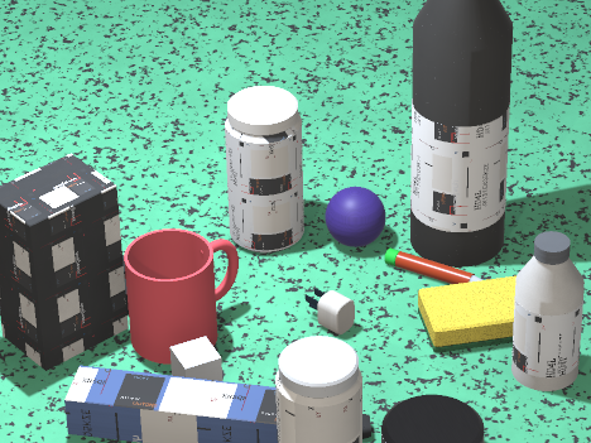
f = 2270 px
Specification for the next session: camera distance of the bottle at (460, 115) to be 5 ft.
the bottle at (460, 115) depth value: 7 ft
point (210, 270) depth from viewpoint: 6 ft
